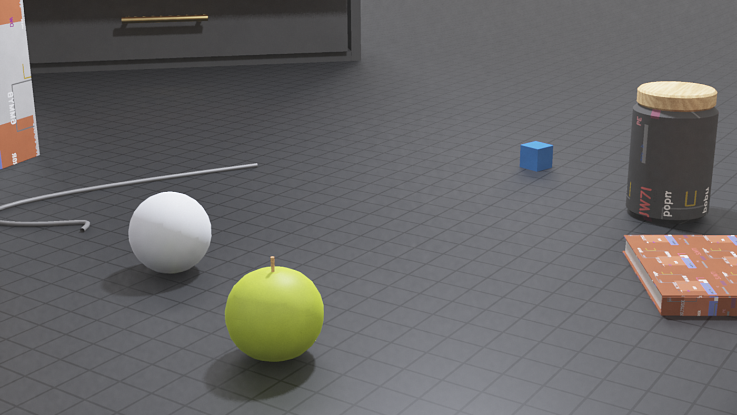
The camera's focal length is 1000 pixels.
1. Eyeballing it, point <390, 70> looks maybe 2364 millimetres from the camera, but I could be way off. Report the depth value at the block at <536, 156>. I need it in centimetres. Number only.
110.8
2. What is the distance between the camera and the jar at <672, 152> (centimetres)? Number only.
91.2
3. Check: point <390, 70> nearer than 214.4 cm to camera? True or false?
True
